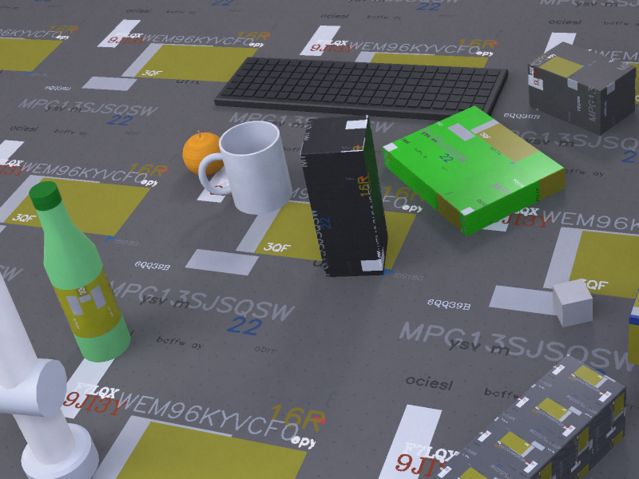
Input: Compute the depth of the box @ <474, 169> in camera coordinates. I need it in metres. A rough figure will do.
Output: About 1.33 meters.
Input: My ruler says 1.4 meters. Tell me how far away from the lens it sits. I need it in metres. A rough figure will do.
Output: 1.4 meters.
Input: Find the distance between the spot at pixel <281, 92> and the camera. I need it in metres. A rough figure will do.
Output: About 1.67 meters.
